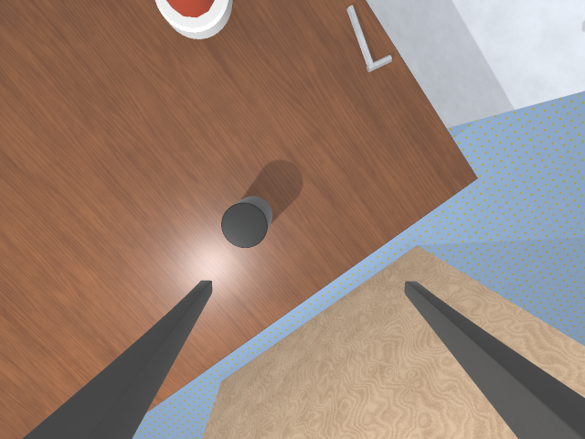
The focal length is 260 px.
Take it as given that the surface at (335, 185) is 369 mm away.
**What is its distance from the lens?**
369 mm

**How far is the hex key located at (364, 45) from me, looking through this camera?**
329 mm

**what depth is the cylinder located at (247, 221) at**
301 mm

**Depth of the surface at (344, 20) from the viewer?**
331 mm

